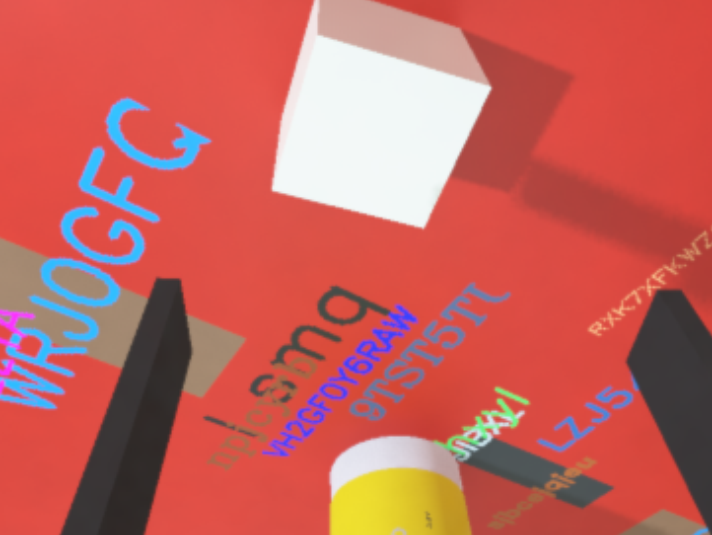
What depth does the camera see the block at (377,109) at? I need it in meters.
0.132 m
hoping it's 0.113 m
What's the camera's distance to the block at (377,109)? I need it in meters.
0.132 m
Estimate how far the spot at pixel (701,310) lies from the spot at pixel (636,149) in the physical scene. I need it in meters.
0.079 m
